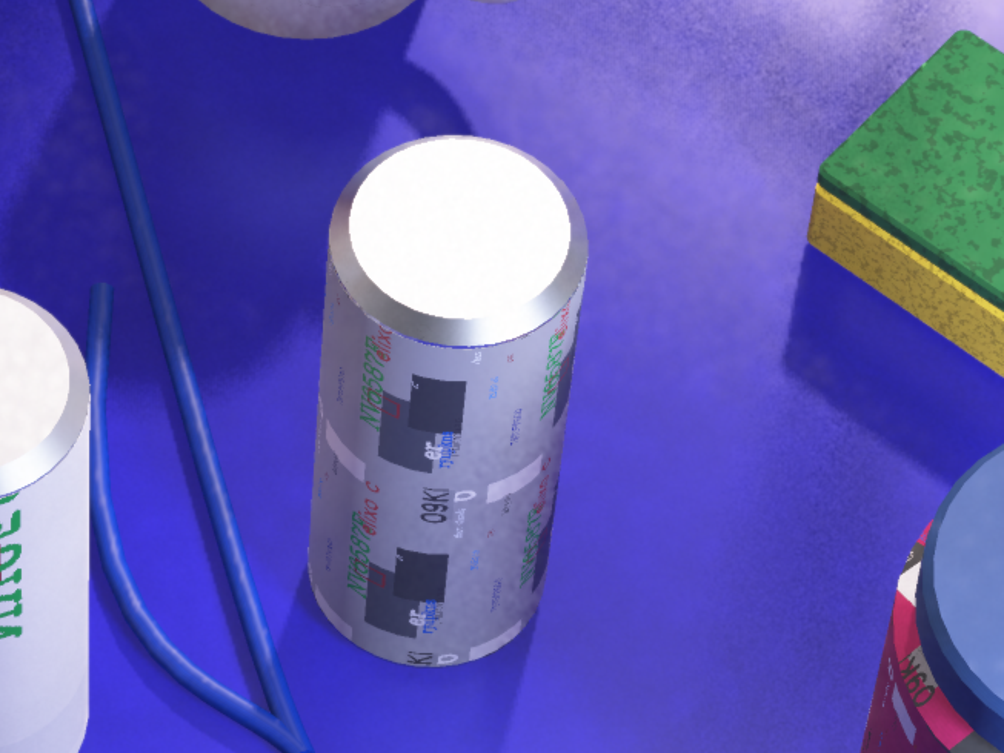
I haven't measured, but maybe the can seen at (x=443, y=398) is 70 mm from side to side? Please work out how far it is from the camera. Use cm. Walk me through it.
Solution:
Physical span ≈ 5.2 cm
Edge pixels: (318, 393), (567, 409)
Span in the image = sqrt((567 - 318)^2 + (409 - 393)^2) = 250 px
Focal length ≈ 5760 px
Distance from the camera = focal length * physical span / span in the image = 5760 * 5.2 / 250 = 119.8 cm
